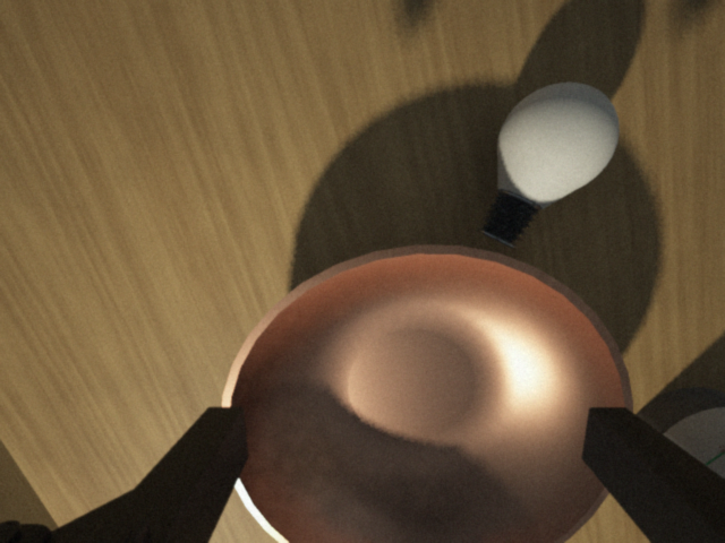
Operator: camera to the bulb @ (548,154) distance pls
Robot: Roughly 104 mm
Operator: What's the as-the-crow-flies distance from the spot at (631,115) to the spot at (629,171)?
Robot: Roughly 21 mm
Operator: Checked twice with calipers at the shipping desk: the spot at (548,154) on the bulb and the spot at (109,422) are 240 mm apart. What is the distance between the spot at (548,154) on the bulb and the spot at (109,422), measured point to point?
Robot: 240 mm
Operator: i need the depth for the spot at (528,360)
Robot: Roughly 152 mm
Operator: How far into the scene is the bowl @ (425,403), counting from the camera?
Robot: Roughly 168 mm
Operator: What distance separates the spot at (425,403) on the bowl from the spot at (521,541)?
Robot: Roughly 70 mm
